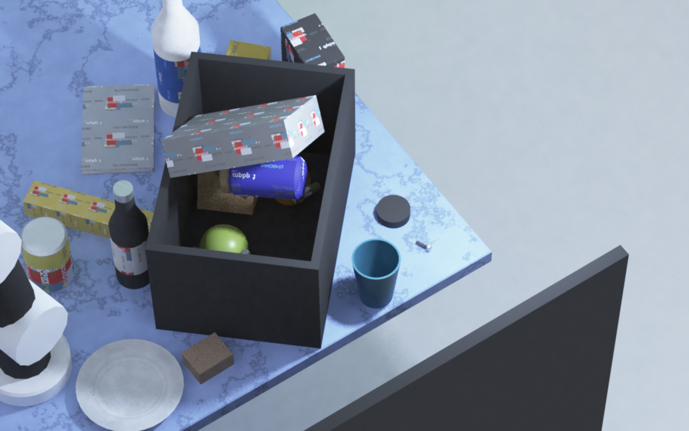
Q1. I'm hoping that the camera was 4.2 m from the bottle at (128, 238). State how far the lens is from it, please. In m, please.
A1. 3.71 m, roughly.

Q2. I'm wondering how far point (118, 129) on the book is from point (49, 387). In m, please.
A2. roughly 0.51 m

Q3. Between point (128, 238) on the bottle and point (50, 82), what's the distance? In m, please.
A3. My estimate is 0.47 m.

